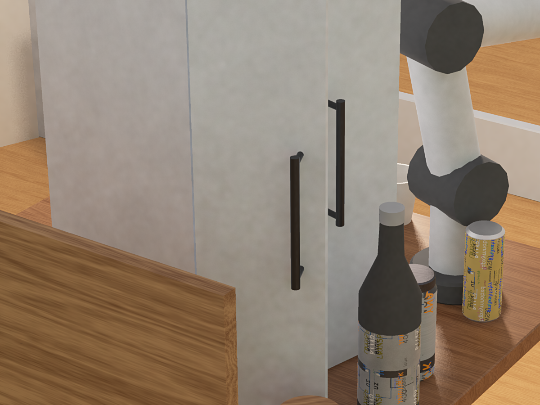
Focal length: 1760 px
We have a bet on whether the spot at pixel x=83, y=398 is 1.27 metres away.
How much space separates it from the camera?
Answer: 1.87 metres.
